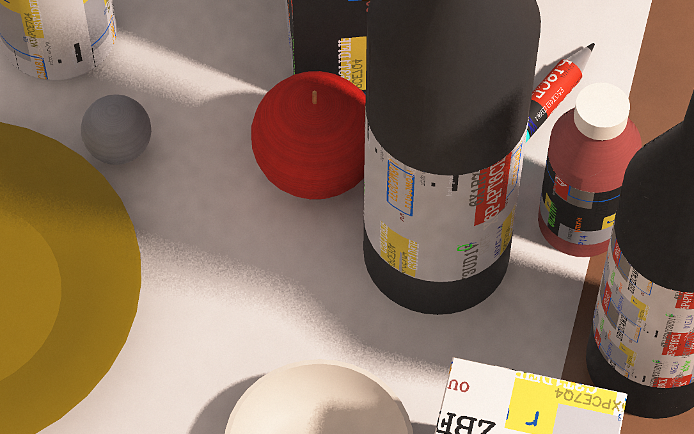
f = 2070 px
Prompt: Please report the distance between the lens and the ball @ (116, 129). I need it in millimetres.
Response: 1241

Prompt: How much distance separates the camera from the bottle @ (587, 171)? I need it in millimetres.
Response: 1165

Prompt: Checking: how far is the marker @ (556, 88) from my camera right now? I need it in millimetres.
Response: 1284

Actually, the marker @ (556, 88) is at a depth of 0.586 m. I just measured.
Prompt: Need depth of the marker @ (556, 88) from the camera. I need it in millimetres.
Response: 586

